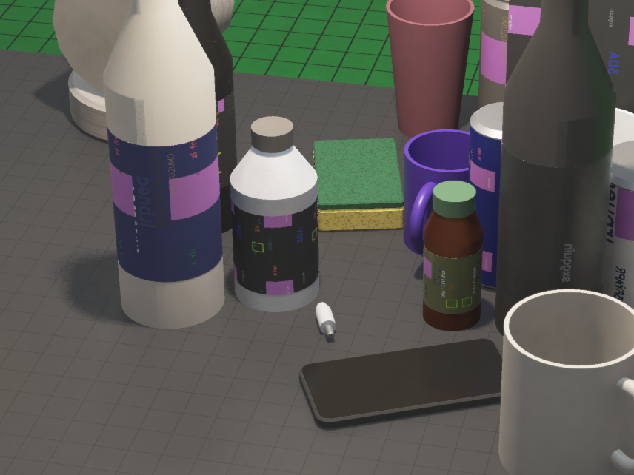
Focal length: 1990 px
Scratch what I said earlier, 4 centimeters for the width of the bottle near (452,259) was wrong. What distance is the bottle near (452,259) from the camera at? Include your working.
Real span ≈ 4.1 cm
Opposite edges: (424, 255), (482, 256)
Span in pixels = √((482 - 424)² + (256 - 255)²) = 58 px
Distance from the camera = focal length · real span / span in pixels = 1990 · 4.1 / 58 = 140.7 cm
